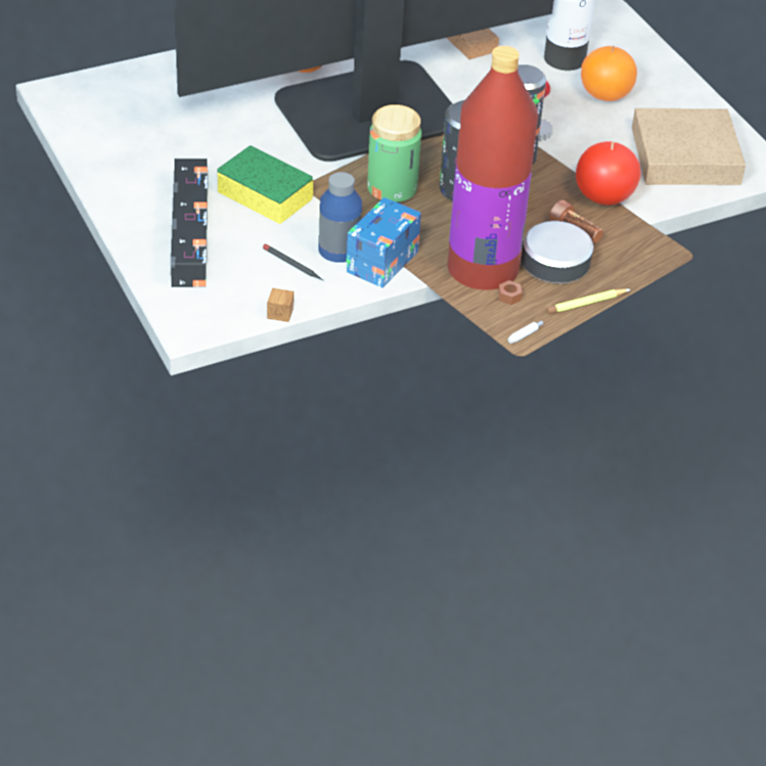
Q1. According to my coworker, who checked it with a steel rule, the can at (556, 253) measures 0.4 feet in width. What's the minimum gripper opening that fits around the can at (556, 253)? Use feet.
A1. 0.4 feet

